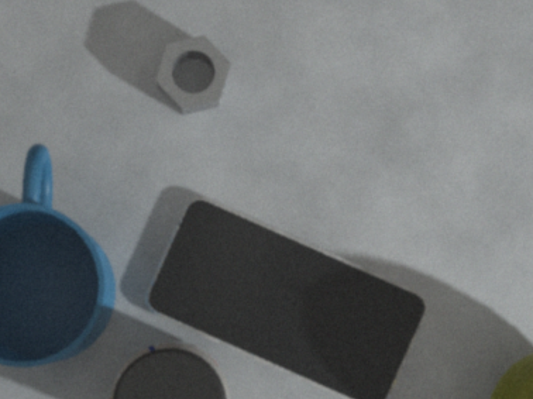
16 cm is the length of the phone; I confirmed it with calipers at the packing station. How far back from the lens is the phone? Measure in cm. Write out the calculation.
Physical size ≈ 16.0 cm (given)
Endpoints: (165, 249), (406, 356)
Size in the image = √((406 - 165)² + (356 - 249)²) = 264 px
Focal length ≈ 1130 px
Distance = focal length · physical size / size in the image = 1130 · 16.0 / 264 = 68.5 cm
